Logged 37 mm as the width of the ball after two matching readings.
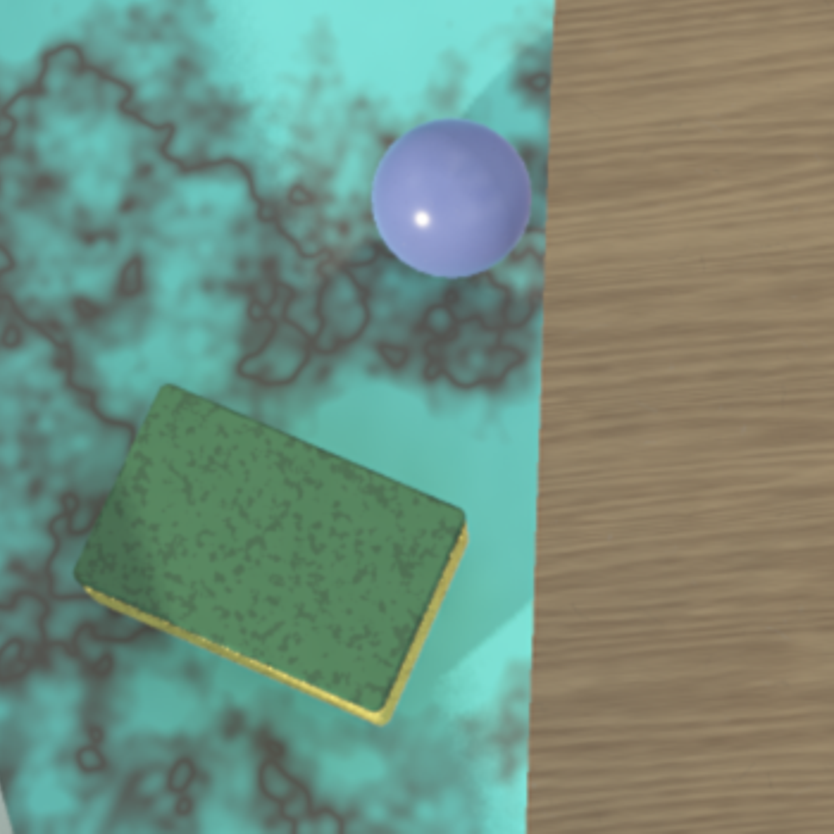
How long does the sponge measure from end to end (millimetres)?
79 mm
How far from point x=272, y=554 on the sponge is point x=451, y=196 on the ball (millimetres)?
92 mm
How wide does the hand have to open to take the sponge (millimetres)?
51 mm
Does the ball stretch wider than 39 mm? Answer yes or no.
no
